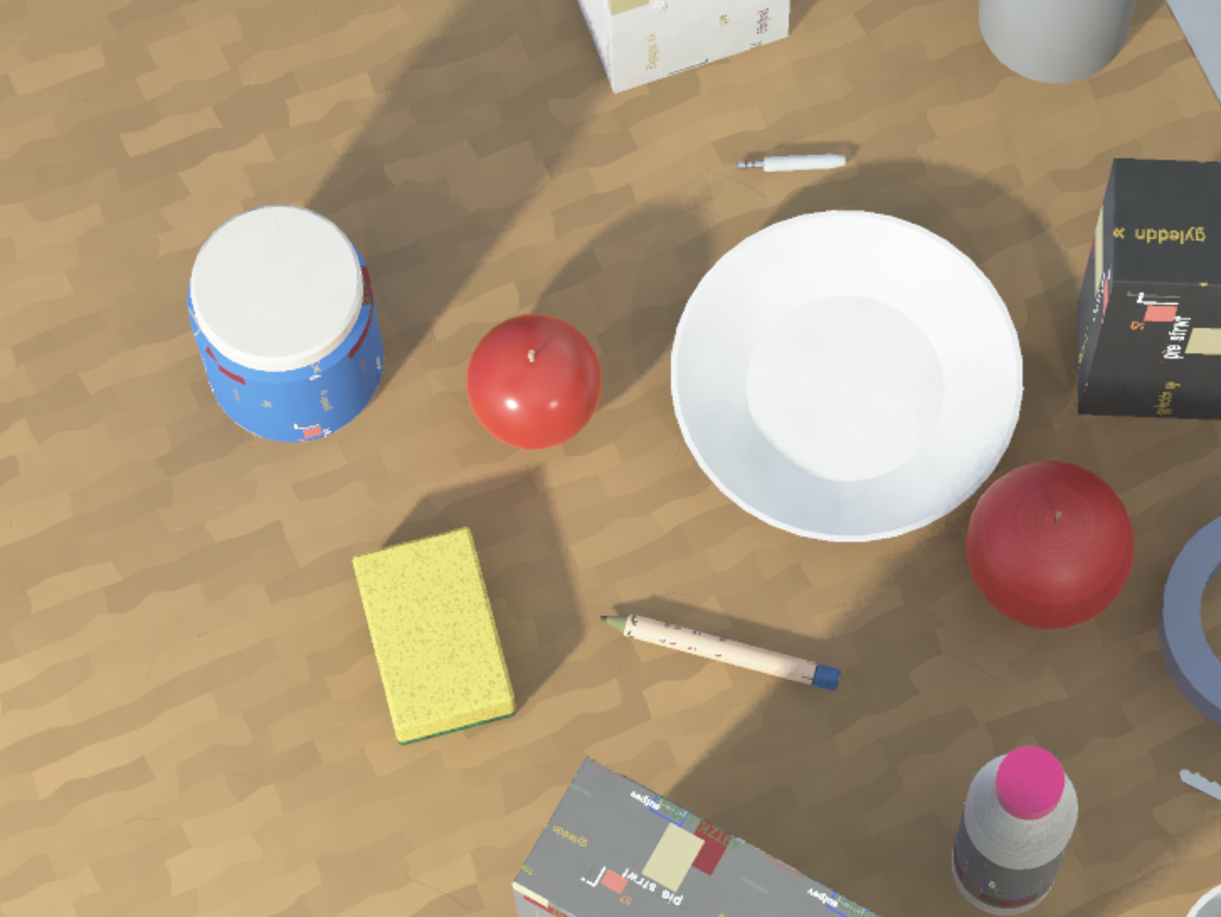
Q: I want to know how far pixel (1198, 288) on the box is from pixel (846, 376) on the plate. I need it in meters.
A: 0.23
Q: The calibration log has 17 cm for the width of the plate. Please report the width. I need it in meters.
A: 0.17
